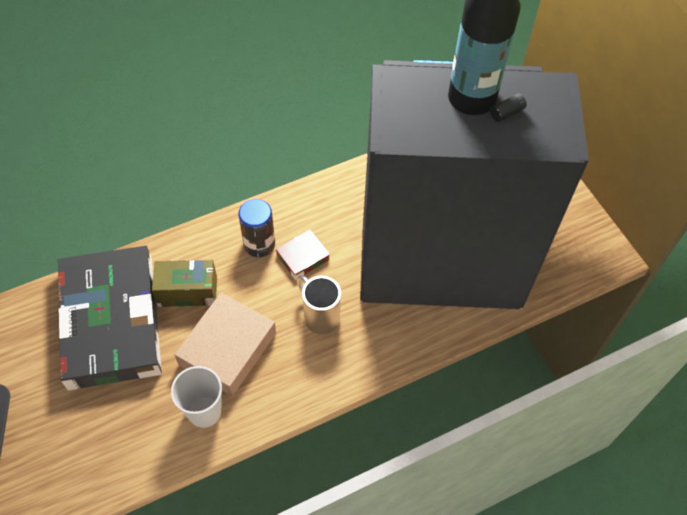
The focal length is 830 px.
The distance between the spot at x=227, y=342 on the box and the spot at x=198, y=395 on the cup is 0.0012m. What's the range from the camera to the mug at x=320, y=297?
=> 1.62m.
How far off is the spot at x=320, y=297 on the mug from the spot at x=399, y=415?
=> 0.75m.
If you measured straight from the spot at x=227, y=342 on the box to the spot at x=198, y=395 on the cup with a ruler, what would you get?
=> I think there's been a mix-up: it looks like 0.11m, not 0.0012m.
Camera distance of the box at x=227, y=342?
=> 1.54m.
